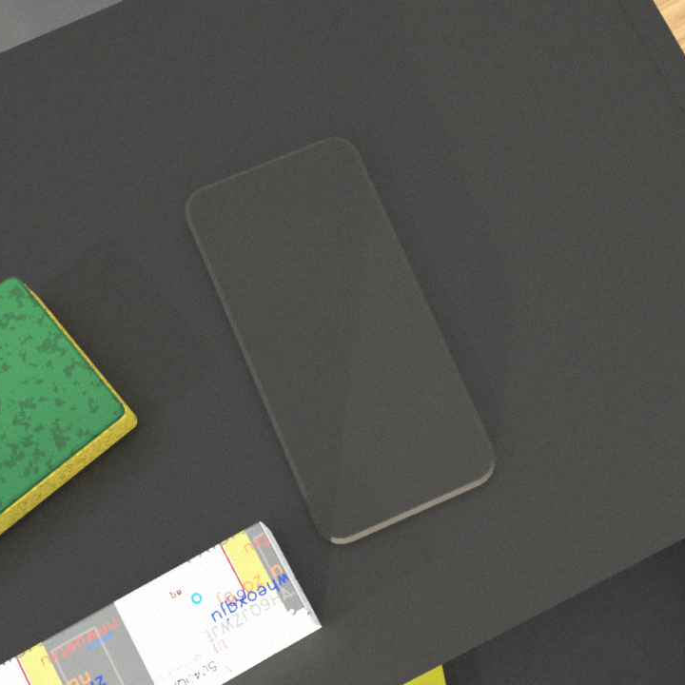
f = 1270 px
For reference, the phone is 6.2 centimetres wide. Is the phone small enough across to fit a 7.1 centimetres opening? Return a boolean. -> True
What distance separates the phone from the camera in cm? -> 41.8 centimetres
